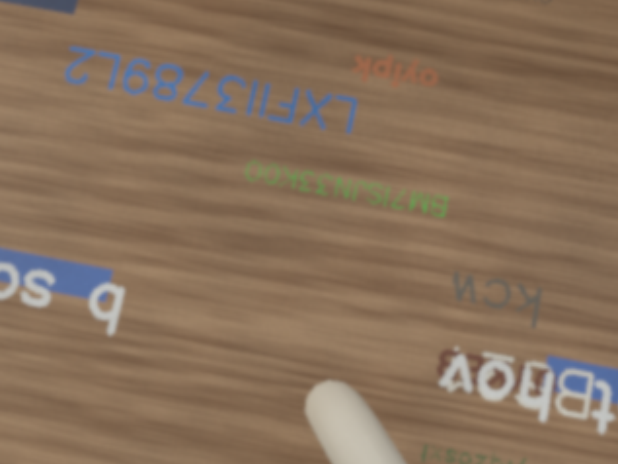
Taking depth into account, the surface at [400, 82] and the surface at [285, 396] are 87 mm apart.
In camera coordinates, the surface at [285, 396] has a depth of 231 mm.
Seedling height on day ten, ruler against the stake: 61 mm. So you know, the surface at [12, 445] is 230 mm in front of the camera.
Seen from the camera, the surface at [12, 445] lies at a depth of 230 mm.
